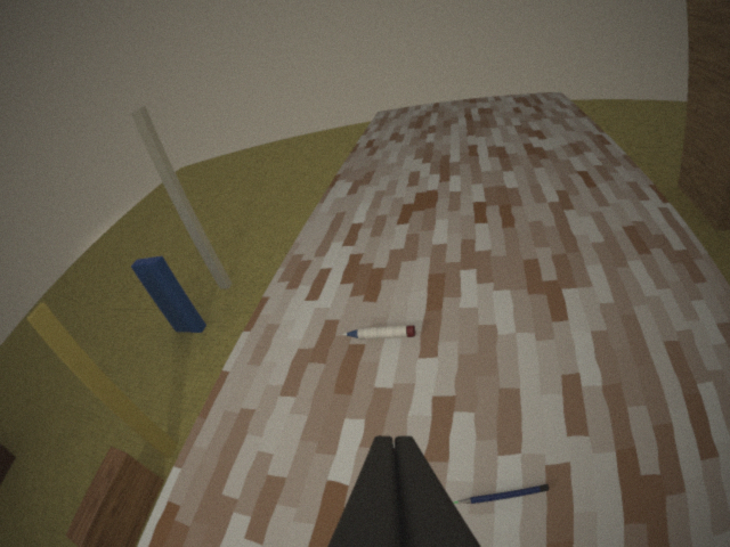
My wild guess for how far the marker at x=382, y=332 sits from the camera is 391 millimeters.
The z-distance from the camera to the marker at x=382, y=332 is 511 millimeters.
